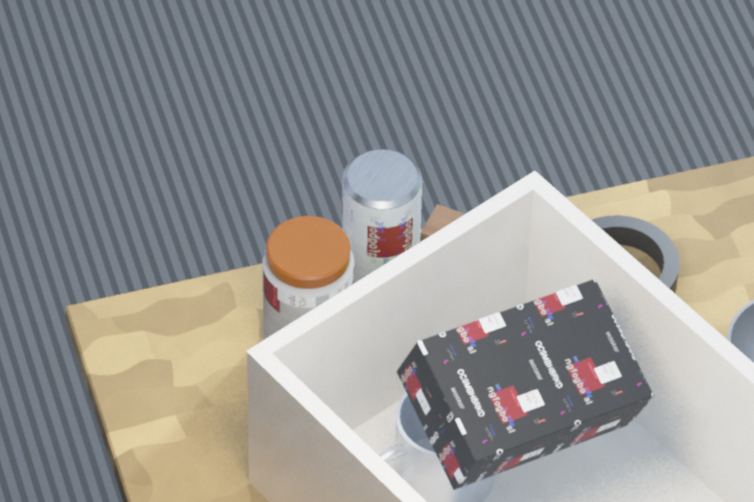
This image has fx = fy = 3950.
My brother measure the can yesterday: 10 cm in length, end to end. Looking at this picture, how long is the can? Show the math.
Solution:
Real size ≈ 10.0 cm (as stated)
So the length is 10.0 cm.
